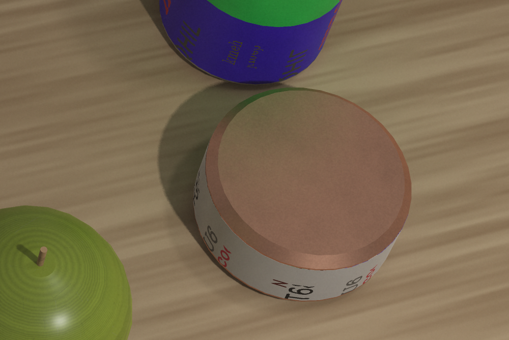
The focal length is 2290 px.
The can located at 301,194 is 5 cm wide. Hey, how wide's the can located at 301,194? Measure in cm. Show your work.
True size ≈ 5.0 cm (your figure)
No estimate is needed, so the answer is 5.0 cm.
